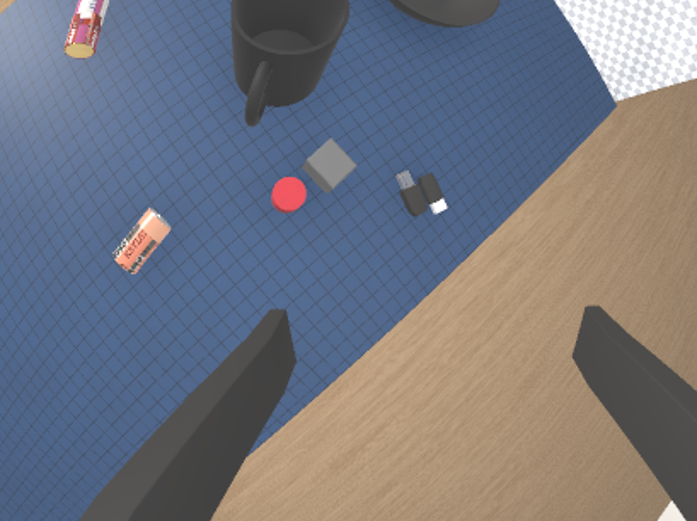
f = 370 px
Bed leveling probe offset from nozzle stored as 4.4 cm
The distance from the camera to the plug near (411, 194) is 33 cm.
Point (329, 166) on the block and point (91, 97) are 24 cm apart.
